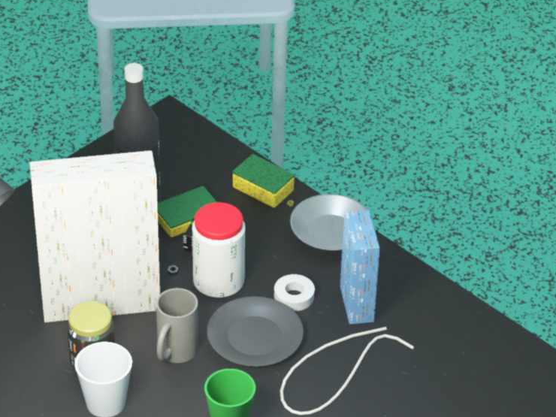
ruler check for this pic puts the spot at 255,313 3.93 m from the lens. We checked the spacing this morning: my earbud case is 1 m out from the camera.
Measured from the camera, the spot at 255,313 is 3.93 m away.
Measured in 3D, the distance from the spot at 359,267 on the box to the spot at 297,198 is 0.44 m.
